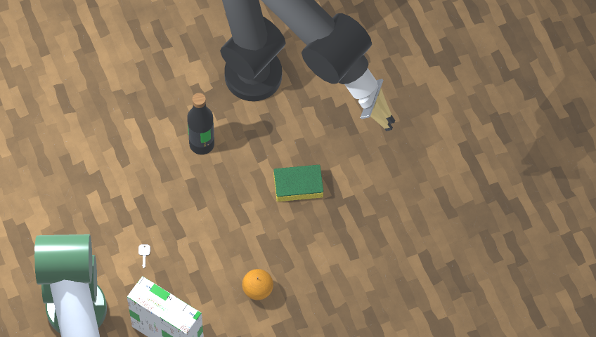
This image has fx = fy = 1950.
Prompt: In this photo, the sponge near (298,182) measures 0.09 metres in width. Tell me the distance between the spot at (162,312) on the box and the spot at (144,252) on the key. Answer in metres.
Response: 0.34 metres.

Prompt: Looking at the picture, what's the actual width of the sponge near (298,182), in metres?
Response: 0.09 metres.

